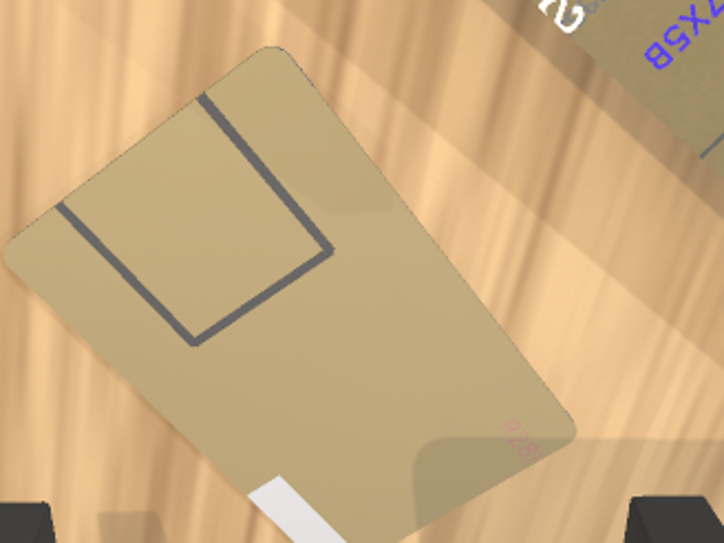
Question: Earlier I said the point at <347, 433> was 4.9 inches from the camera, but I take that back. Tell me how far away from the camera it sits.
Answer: 6.6 inches.

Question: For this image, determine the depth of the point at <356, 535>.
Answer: 7 inches.

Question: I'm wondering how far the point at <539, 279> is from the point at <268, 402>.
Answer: 1.9 inches.

